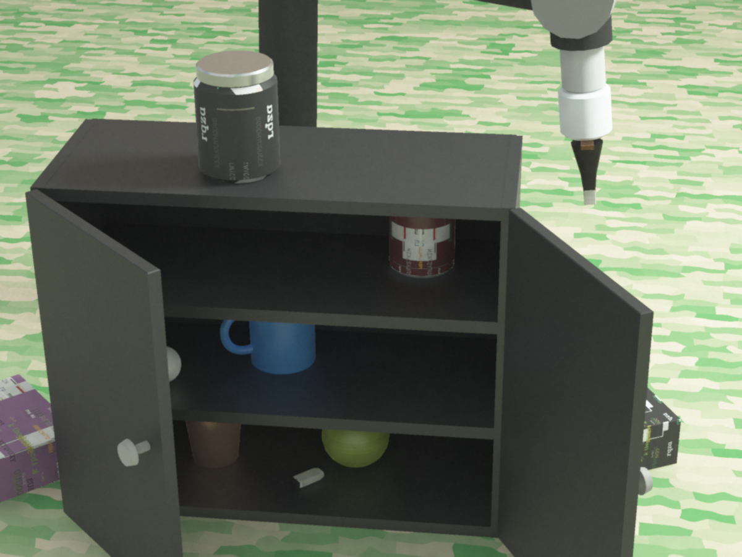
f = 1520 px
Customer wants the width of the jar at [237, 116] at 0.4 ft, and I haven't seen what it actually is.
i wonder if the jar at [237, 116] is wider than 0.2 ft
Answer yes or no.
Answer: Yes
